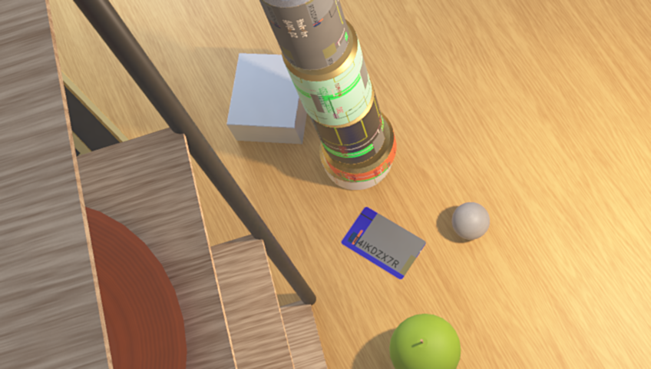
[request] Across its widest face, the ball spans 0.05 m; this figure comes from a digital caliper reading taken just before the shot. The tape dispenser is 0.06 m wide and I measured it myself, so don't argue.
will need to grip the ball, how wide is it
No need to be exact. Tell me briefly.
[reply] Edge to edge, the ball spans 0.05 m.
